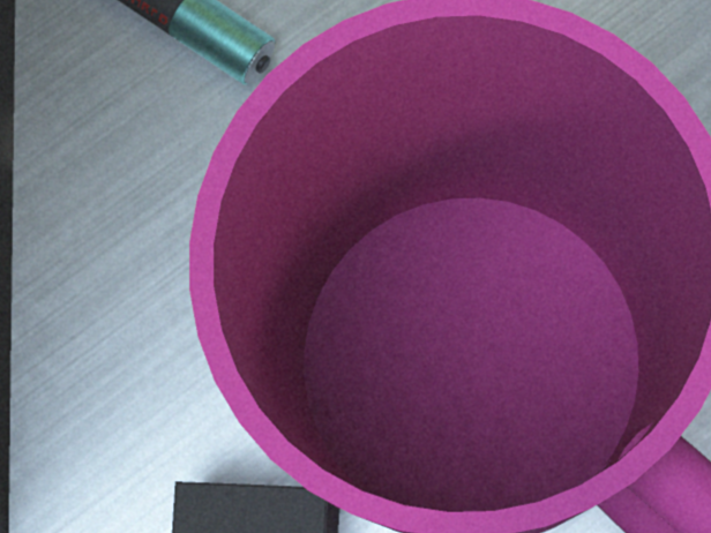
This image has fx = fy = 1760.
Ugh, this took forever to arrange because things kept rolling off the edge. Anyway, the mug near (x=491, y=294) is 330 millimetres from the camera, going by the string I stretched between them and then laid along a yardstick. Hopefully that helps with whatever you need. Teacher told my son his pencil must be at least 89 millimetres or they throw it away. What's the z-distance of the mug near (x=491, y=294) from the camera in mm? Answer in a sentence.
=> The stated value is 330 millimetres.
